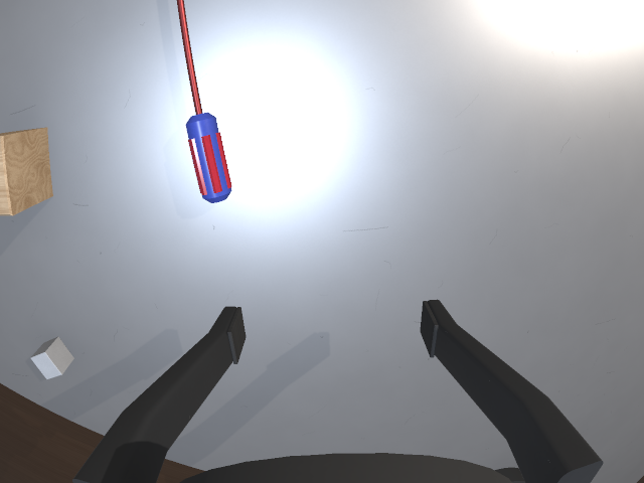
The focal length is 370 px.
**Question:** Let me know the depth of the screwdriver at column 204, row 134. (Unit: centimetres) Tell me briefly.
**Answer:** 15.1 cm from the camera.

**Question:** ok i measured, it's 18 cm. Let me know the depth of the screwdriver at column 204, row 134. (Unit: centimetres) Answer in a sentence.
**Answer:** The camera is 18 cm from the screwdriver at column 204, row 134.

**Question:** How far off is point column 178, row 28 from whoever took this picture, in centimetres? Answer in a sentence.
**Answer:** That's 17.4 cm.

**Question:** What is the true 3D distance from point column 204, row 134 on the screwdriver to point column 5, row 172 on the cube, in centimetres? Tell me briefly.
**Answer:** 11.9 cm

